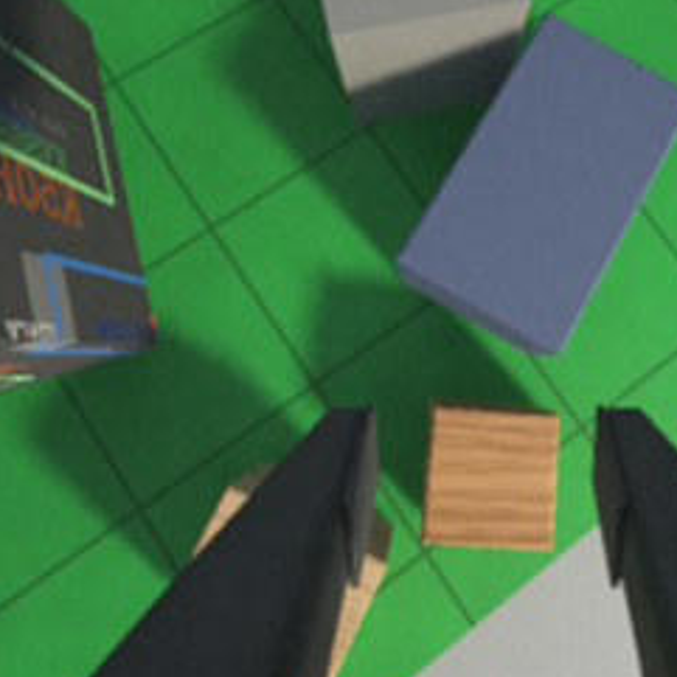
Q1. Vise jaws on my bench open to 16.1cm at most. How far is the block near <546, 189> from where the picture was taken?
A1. Roughly 15.7cm from the viewpoint.

